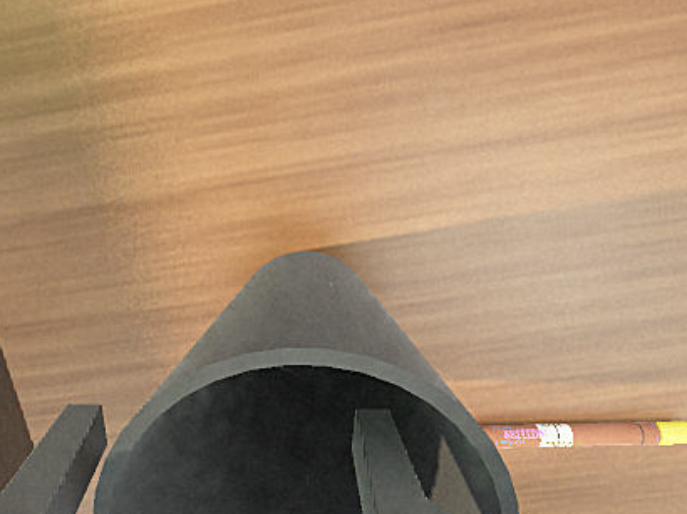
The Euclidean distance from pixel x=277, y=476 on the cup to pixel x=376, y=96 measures 13.2cm.
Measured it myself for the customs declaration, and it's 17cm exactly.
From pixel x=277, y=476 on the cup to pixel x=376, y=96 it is 17cm.
